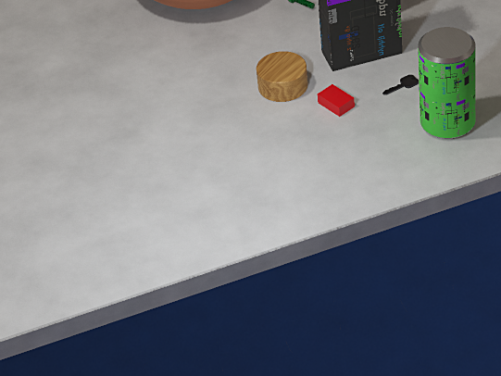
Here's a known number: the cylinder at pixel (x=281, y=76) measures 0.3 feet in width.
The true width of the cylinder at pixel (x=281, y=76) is 0.3 feet.
